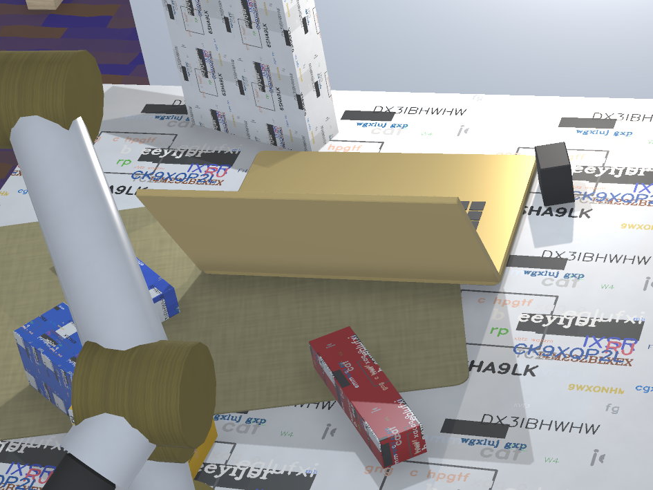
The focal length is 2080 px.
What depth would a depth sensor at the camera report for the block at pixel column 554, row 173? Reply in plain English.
Seen from the camera, the block at pixel column 554, row 173 lies at a depth of 2.34 meters.
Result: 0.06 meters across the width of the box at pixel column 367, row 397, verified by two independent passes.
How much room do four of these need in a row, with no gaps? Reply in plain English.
It works out to 0.24 meters.
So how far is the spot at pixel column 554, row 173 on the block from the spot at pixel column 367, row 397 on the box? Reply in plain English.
The distance from the spot at pixel column 554, row 173 on the block to the spot at pixel column 367, row 397 on the box is 0.44 meters.
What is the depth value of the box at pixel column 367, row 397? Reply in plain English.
The camera depth at the box at pixel column 367, row 397 is 2.26 meters.
